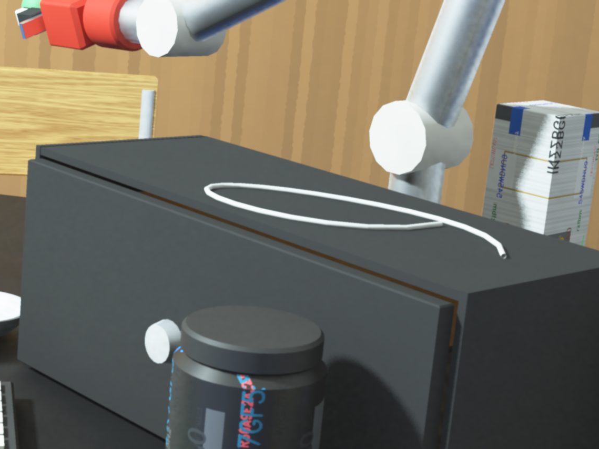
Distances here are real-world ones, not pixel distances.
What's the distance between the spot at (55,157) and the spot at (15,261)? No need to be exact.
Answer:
13 in
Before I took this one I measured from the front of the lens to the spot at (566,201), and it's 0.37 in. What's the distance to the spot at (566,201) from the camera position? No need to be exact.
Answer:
0.37 in can't be right. It looks like about 48 in.
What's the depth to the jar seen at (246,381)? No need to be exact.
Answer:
28 in
